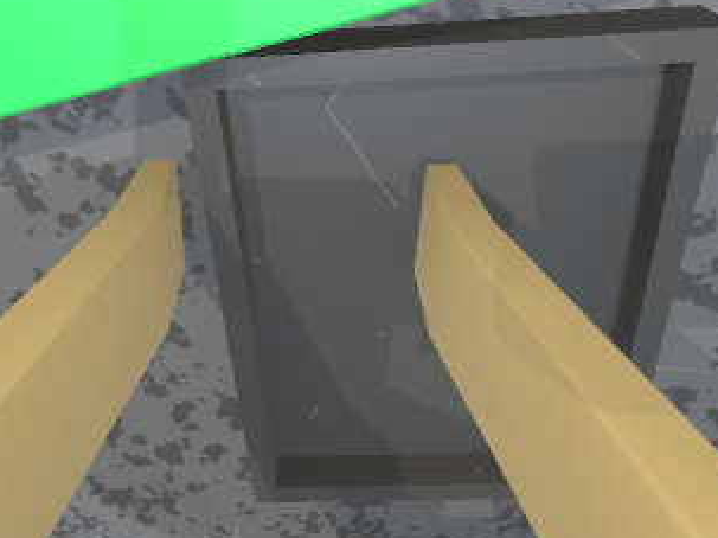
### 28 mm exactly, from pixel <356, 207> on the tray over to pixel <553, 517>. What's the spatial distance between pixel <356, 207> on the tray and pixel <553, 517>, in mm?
28 mm.

